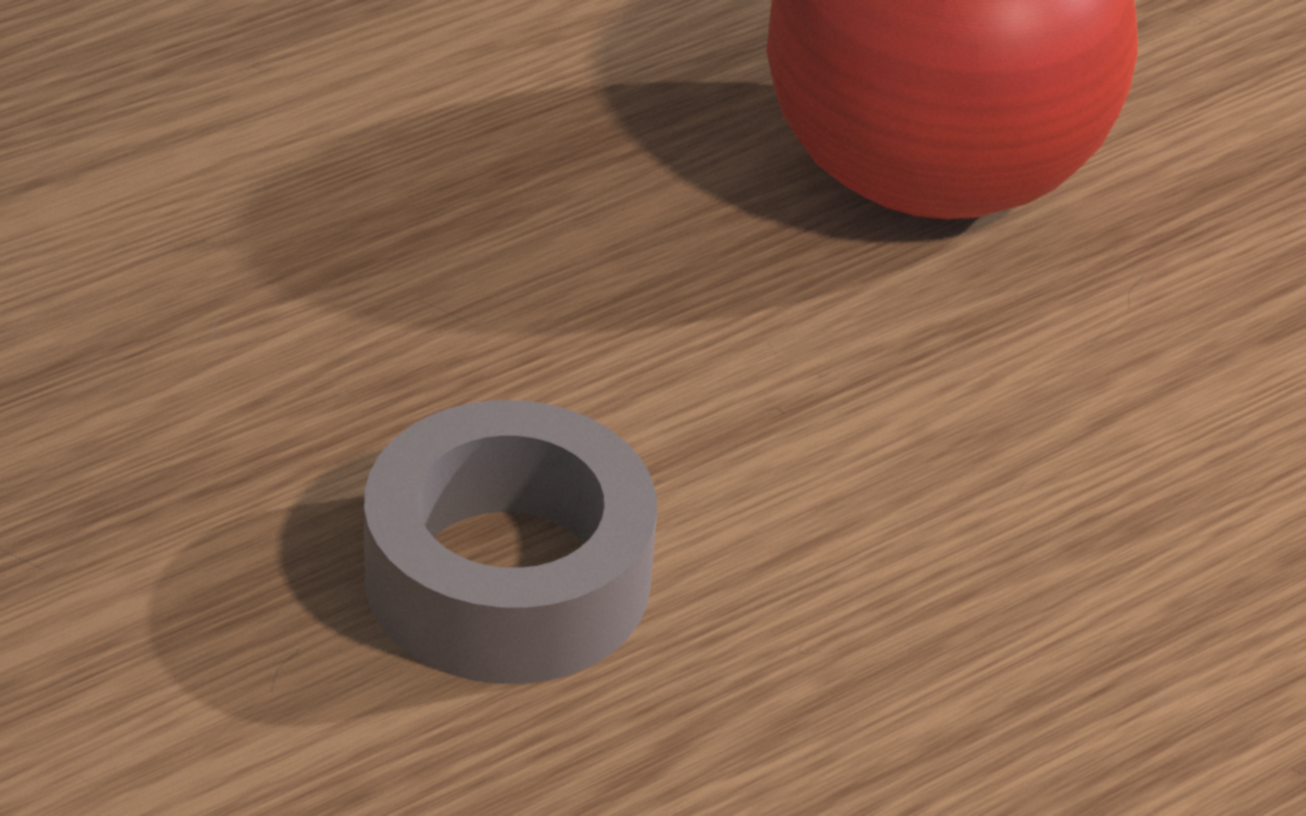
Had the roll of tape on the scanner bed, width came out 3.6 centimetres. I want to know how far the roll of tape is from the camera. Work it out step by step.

Physical size ≈ 3.6 cm (your figure)
Edge pixels: (364, 542), (653, 542)
Size in pixels = 653 − 364 = 289 px
Focal length ≈ 3160 px
Depth = focal length × physical size / size in pixels = 3160 × 3.6 / 289 = 39.4 cm
